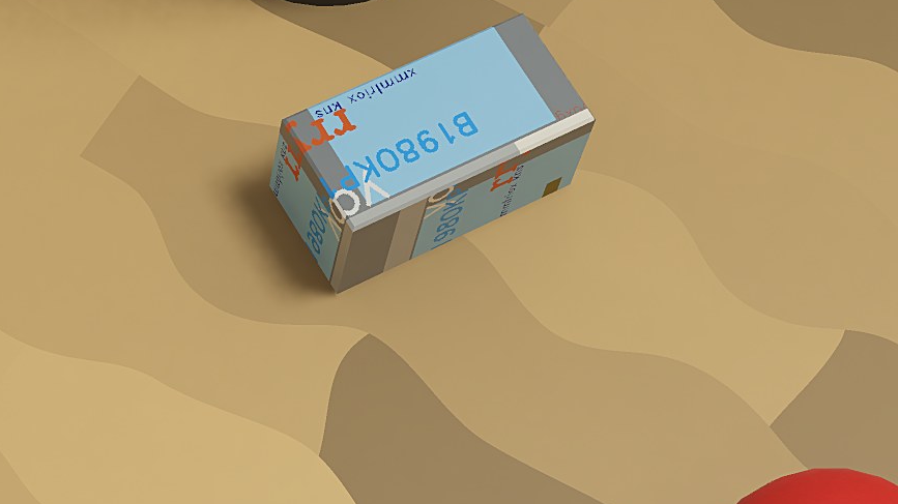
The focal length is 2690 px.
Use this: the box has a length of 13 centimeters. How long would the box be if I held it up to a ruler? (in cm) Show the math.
Actual size: about 13.0 cm (from the question)
No estimate is needed, so the answer is 13.0 cm.
